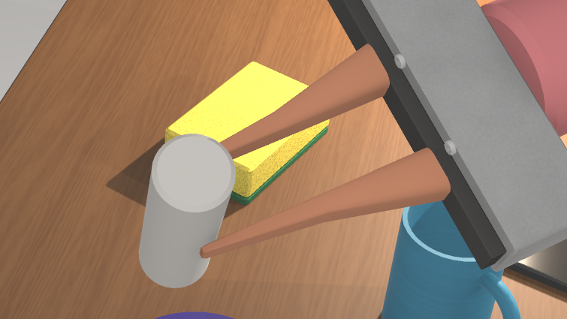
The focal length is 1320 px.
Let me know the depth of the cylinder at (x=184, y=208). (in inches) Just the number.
14.9

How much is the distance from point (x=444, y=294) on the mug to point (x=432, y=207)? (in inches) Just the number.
2.4

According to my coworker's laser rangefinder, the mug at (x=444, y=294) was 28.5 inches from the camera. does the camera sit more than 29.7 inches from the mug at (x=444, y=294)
no

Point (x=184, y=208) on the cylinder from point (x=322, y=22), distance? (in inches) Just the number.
27

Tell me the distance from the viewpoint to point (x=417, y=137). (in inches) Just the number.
16.2

